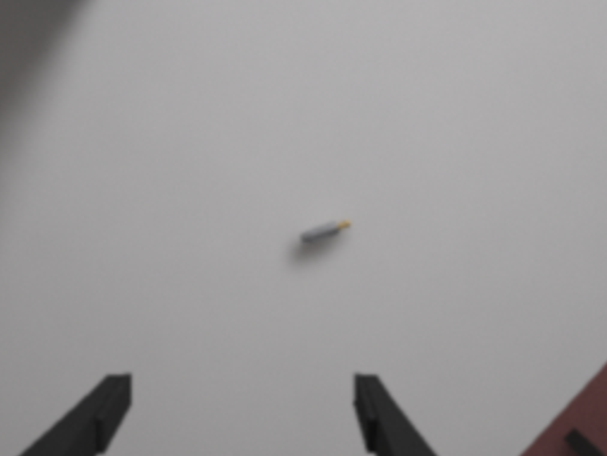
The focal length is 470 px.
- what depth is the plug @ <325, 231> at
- 35.9 centimetres
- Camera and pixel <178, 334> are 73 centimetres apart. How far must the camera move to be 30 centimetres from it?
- 43 centimetres
